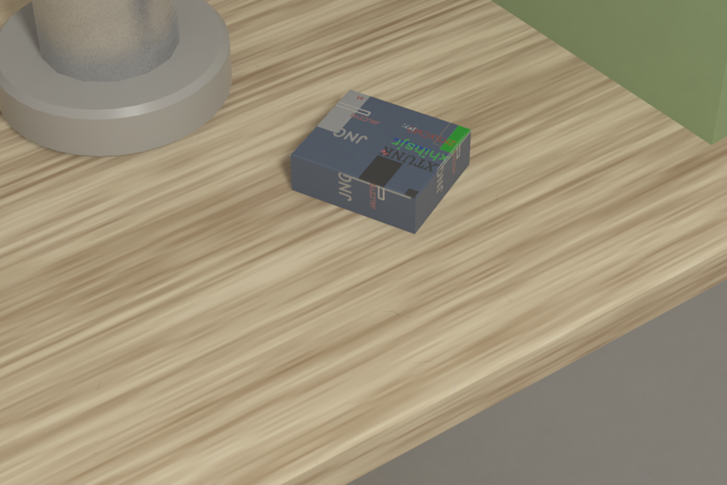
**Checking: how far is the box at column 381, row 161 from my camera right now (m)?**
0.915 m

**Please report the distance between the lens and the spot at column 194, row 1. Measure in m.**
1.019 m

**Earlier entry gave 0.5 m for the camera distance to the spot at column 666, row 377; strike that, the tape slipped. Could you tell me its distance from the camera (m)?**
1.912 m

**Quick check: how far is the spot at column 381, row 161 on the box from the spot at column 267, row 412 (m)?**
0.174 m

